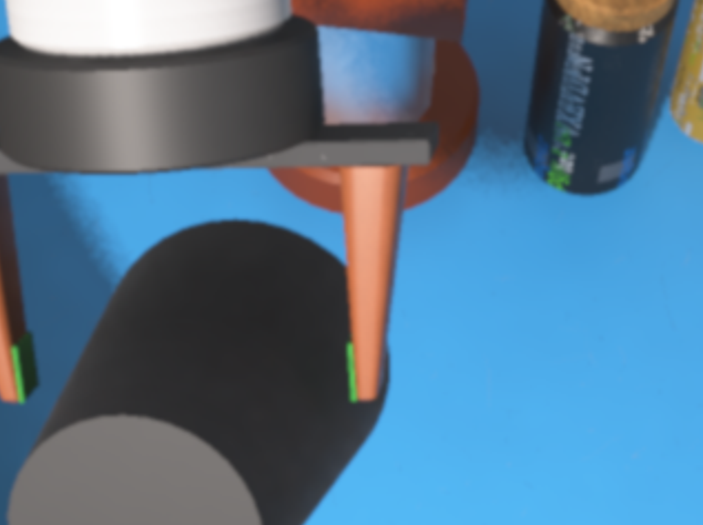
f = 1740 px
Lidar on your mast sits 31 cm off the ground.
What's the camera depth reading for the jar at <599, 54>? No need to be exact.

Around 80 cm

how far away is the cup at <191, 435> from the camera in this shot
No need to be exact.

Around 39 cm

